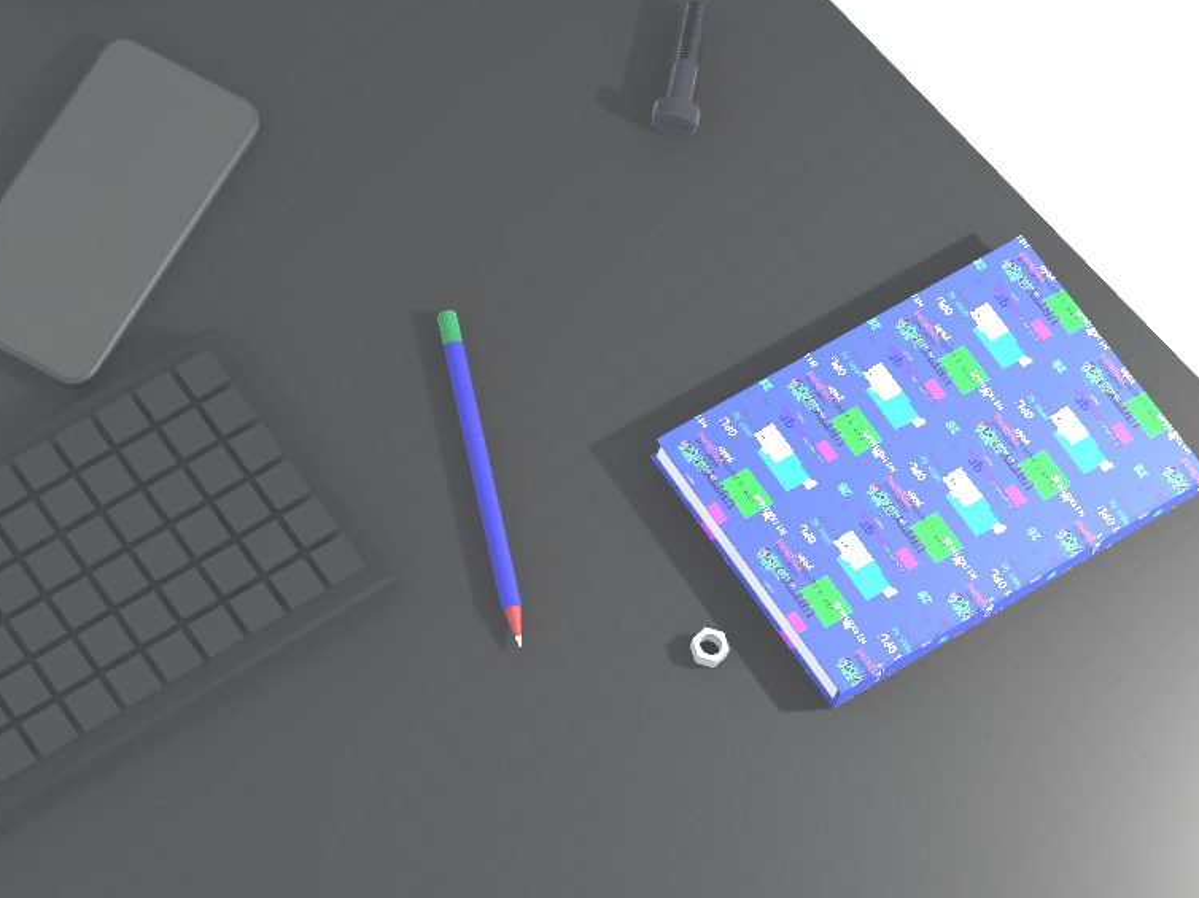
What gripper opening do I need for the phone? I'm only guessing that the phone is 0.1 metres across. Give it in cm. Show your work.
Distance from the camera ~ 177.3 cm
Endpoints: (23, 163), (170, 261)
Size in pixels = sqrt((170 - 23)**2 + (261 - 163)**2) = 177 px
Focal length ~ 4370 px
Real size = distance from the camera * size in pixels / focal length = 177.3 * 177 / 4370 = 7.2 cm
